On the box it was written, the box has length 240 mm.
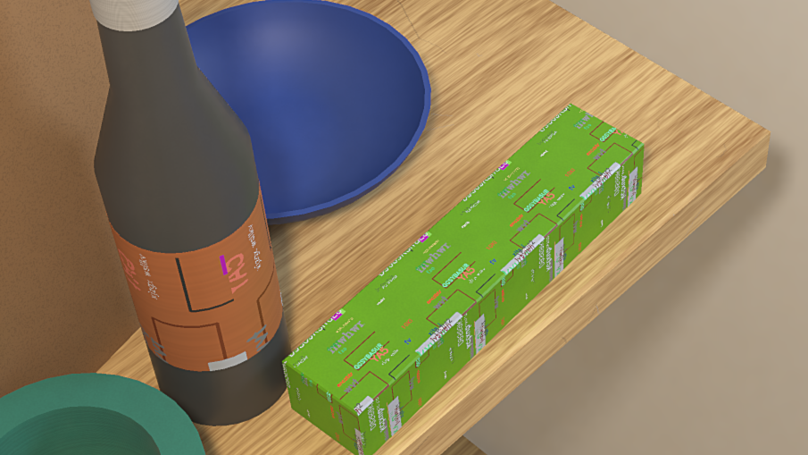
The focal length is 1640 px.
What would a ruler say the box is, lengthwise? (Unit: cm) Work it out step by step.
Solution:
Real size = 24.0 cm (your figure)
There's nothing to calculate: the length is 24.0 cm.
